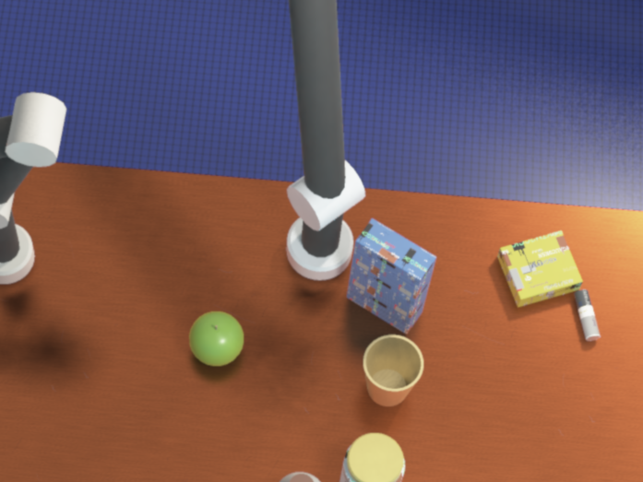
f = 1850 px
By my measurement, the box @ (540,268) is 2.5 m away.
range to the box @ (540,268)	2.5 m
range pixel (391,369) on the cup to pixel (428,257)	0.2 m
